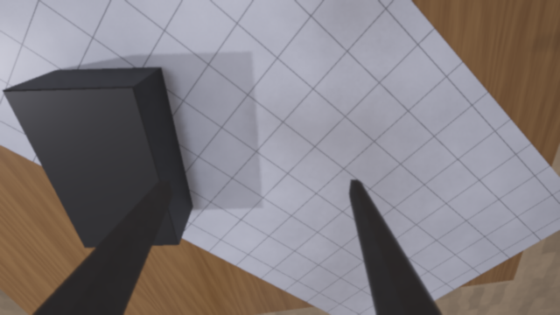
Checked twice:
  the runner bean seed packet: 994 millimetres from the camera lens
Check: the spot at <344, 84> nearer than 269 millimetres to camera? yes
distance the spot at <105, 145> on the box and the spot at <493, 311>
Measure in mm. 2190 millimetres
